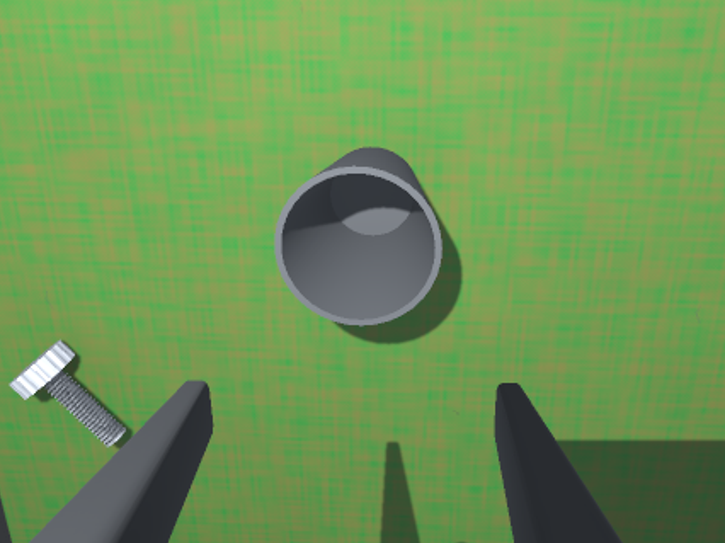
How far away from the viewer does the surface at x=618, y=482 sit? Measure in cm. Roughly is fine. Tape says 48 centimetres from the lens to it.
48 centimetres
